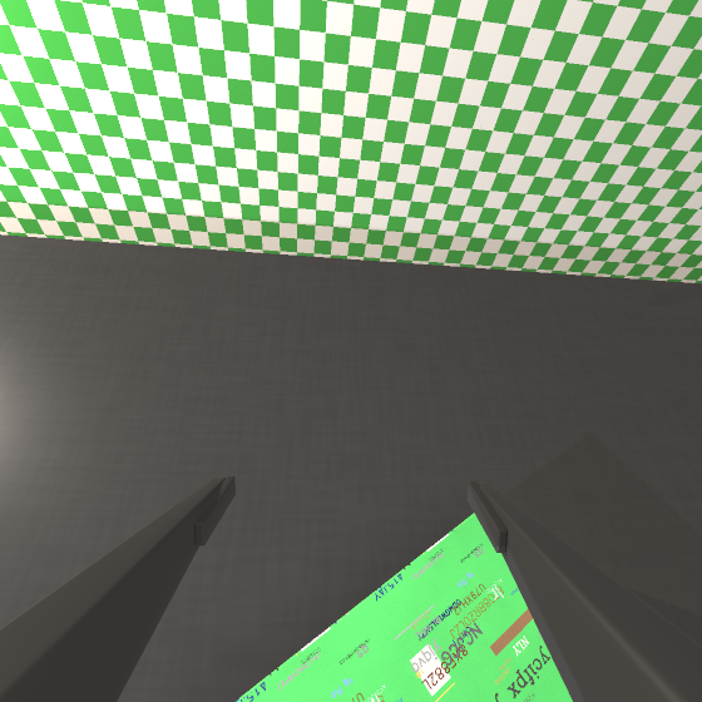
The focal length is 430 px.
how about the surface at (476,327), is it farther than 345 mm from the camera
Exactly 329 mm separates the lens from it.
no
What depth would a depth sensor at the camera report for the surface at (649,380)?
316 mm
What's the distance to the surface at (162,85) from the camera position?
427 mm
